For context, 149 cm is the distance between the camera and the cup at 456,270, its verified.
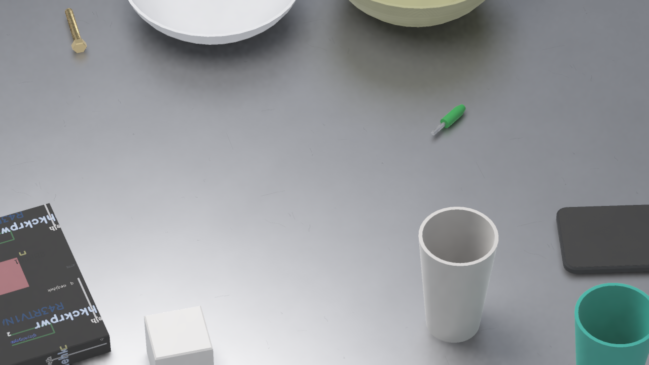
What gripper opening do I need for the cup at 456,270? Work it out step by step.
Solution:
Distance from the camera = 149.0 cm (given)
Opposite edges: (422, 274), (490, 274)
Size in the image = 490 - 422 = 68 px
Focal length: about 2390 px
Real size = distance from the camera * size in the image / focal length = 149.0 * 68 / 2390 = 4.2 cm
